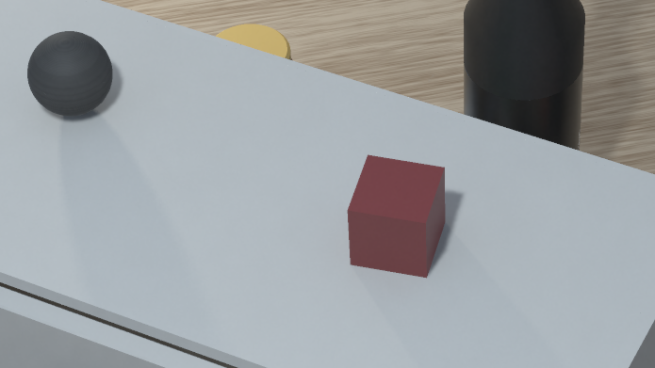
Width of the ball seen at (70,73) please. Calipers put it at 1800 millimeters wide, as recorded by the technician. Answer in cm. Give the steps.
1800 millimeters can't be right, so I'll go by the picture.
Depth ≈ 124.7 cm
Edges: (40, 43), (99, 102)
Size in the image = sqrt((99 - 40)^2 + (102 - 43)^2) = 83 px
Focal length ≈ 2500 px
Real size = depth * size in the image / focal length = 124.7 * 83 / 2500 = 4.1 cm
